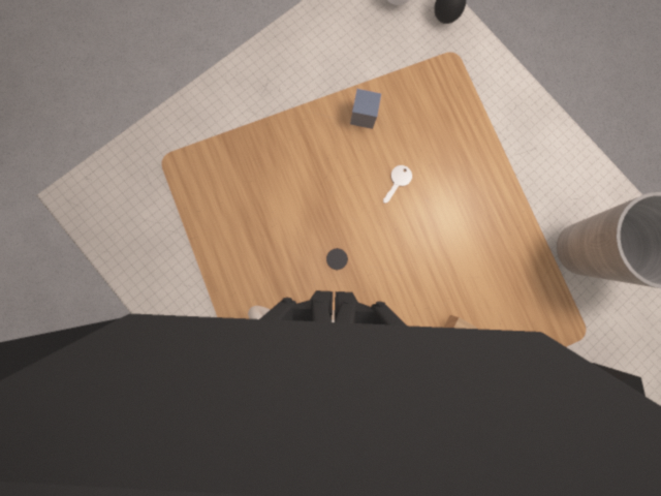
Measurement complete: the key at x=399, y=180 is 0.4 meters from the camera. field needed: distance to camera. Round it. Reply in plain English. The depth is 0.4 meters.
